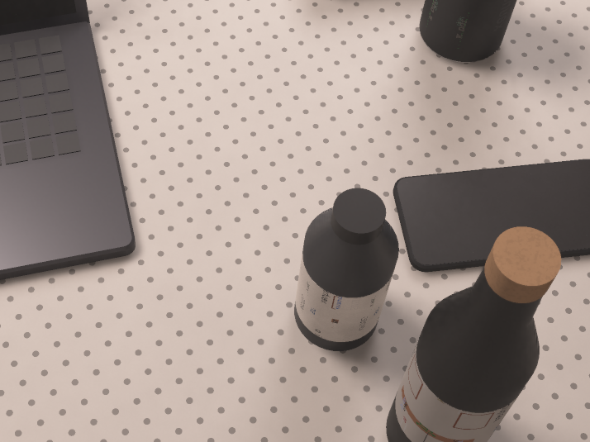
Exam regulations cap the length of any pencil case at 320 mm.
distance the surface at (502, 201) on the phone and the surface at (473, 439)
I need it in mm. They're about 214 mm apart.
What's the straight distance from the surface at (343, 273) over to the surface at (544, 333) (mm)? Somewhere around 176 mm.
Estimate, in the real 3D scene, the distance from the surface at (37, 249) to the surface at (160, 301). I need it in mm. I'd say 91 mm.
